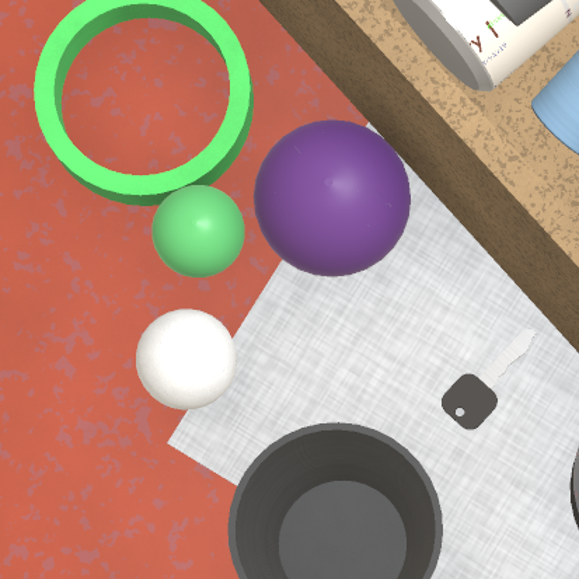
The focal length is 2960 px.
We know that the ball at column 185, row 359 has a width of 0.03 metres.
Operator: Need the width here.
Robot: 0.03 metres
